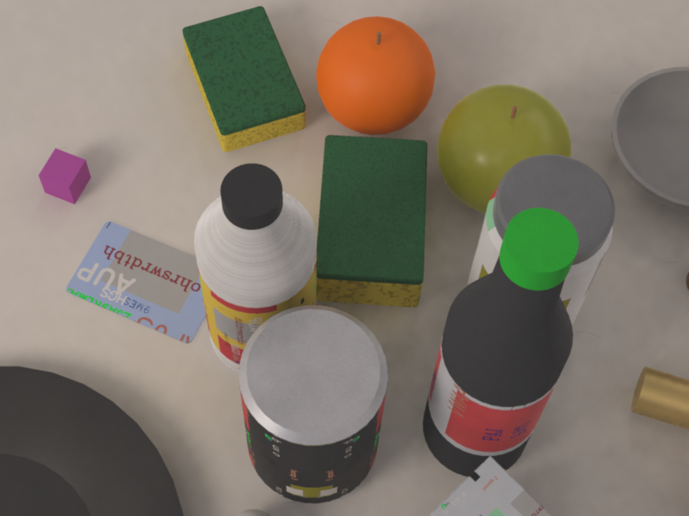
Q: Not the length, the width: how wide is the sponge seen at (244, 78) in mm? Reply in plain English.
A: About 60 mm.
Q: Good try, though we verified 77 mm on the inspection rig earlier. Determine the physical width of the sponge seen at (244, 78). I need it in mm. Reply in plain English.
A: 77 mm
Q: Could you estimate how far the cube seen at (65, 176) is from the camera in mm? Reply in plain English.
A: 993 mm from the camera.
